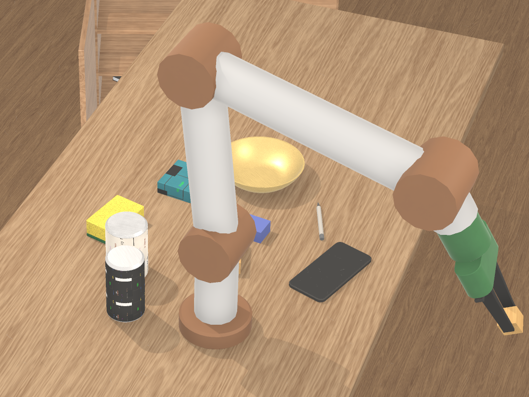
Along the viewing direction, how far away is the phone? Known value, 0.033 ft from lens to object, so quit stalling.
I think there's been a mix-up: it looks like 9.5 ft, not 0.033 ft.

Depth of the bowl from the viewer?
10.3 ft

